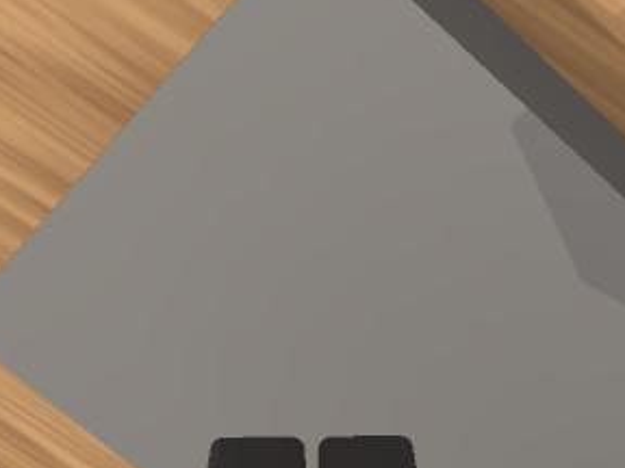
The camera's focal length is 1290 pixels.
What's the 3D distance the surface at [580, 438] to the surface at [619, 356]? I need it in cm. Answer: 1.3 cm
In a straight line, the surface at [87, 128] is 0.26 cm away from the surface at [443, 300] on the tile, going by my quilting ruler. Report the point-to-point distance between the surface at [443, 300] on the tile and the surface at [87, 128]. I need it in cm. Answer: That 0.26 cm doesn't fit this picture. I'd estimate 4.3 cm.
